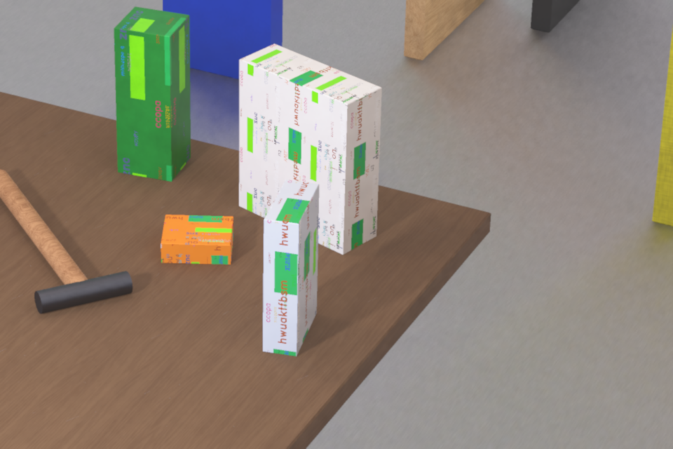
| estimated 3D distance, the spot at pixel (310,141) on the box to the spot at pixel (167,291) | 0.25 metres |
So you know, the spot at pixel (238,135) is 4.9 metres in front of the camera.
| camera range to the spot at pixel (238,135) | 4.9 metres |
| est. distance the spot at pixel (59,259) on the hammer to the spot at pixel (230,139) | 2.25 metres |
